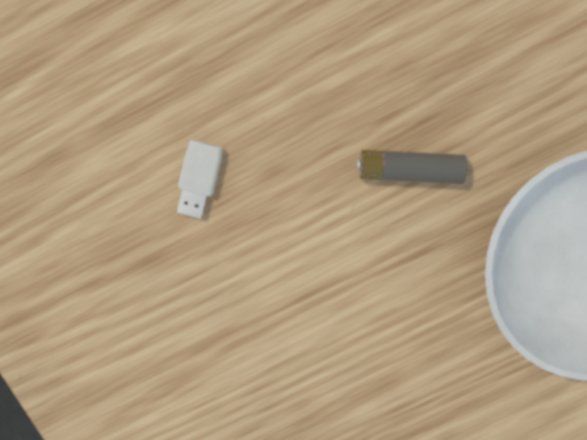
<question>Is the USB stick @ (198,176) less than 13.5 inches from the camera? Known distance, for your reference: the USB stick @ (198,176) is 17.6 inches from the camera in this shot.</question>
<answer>nope</answer>
